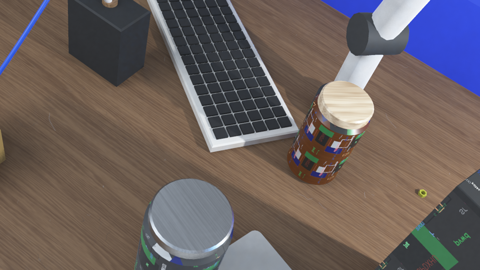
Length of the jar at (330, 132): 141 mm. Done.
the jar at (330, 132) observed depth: 633 mm
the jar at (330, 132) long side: 141 mm
